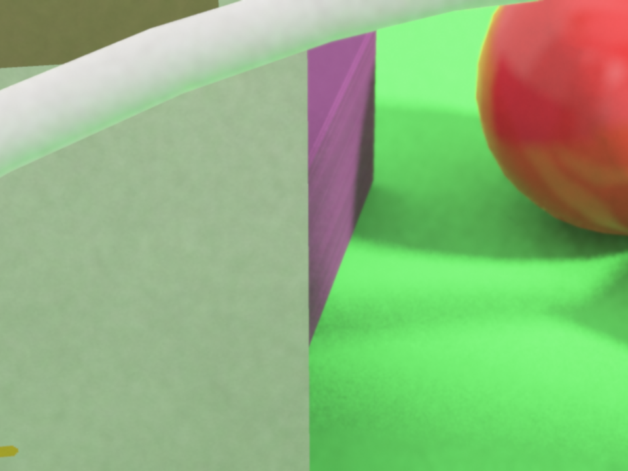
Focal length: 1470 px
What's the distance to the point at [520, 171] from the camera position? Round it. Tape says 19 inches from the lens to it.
19 inches
